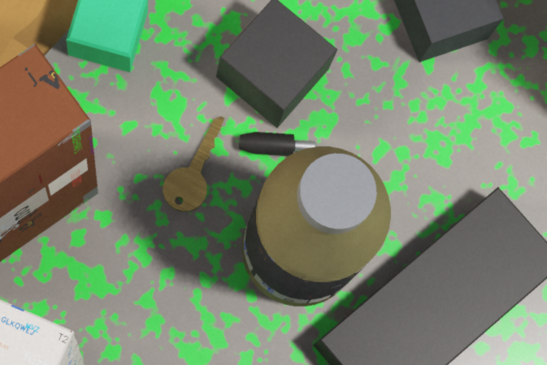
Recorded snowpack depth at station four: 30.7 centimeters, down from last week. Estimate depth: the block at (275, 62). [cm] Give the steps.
Physical size ≈ 4.3 cm
Opposite edges: (241, 33), (309, 91)
Apparent size = √((309 − 241)² + (91 − 33)²) = 89 px
Focal length ≈ 1700 px
Distance = focal length × physical size / apparent size = 1700 × 4.3 / 89 = 82.1 cm
